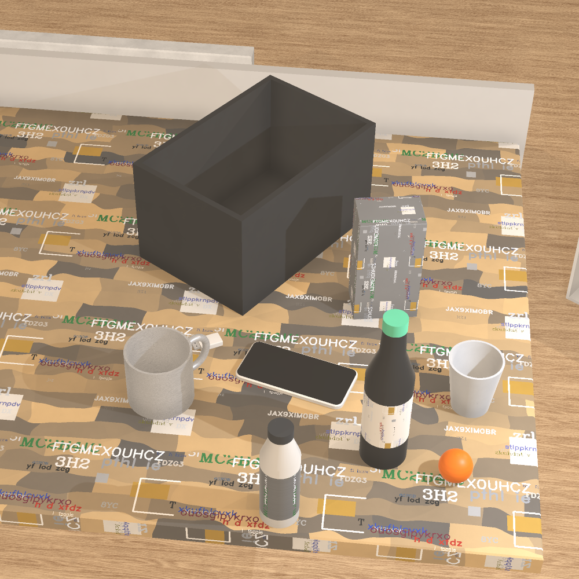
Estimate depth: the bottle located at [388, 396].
Approximately 1.51 meters.
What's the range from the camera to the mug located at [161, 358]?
Approximately 1.7 meters.
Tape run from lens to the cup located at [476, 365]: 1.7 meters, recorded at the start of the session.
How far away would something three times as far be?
5.1 meters.
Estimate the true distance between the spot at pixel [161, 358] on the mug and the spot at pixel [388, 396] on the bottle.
Approximately 0.35 meters.
